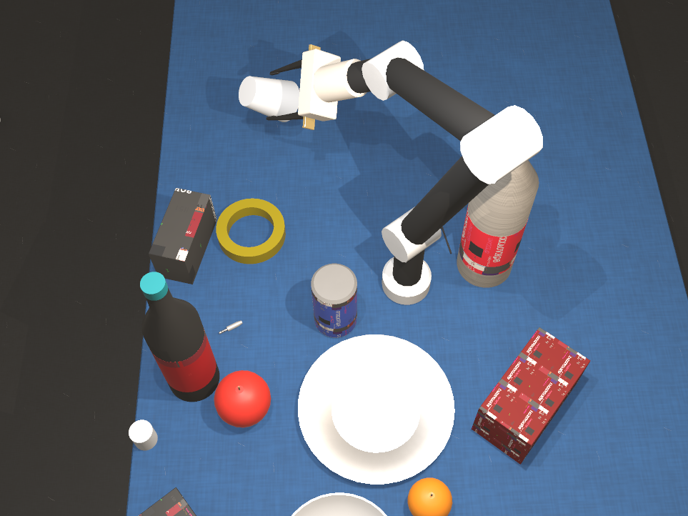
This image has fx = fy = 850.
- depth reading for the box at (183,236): 130.3 cm
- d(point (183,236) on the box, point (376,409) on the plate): 39.3 cm
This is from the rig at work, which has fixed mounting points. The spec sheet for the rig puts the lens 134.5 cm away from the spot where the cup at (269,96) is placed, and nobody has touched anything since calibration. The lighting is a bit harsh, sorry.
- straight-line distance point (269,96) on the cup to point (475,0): 54.4 cm
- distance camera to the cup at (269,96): 134.5 cm
